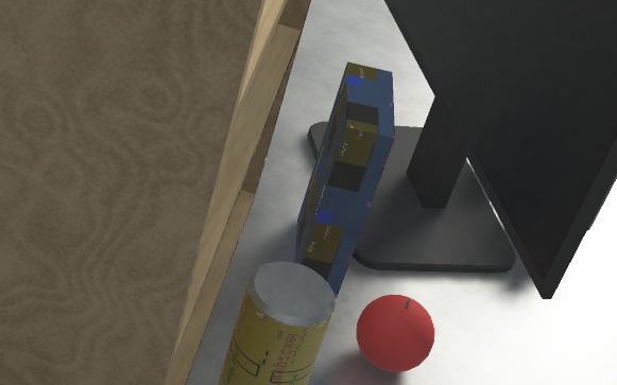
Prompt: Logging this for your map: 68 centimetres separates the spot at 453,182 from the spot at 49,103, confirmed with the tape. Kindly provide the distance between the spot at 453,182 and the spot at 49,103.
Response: Straight line: 68 centimetres.

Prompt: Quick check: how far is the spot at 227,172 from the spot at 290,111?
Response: It comes to 46.1 centimetres.

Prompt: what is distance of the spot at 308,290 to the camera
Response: The depth is 89.3 centimetres.

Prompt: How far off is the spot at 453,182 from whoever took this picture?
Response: It's 119.5 centimetres away.

